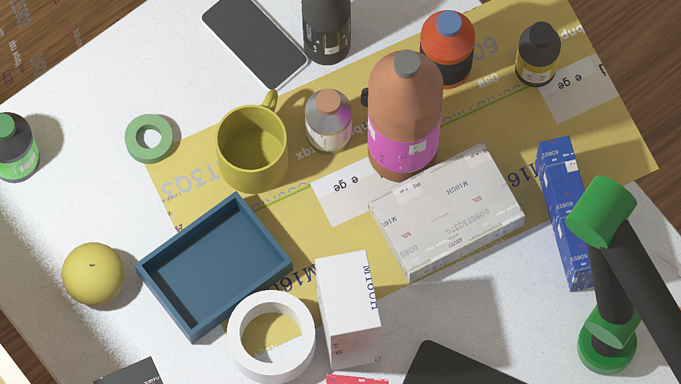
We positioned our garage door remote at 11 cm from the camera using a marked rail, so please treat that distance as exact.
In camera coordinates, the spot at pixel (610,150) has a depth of 331 cm.
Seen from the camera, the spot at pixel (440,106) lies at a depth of 312 cm.
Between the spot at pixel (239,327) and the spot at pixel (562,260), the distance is 41 cm.
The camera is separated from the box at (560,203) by 320 cm.
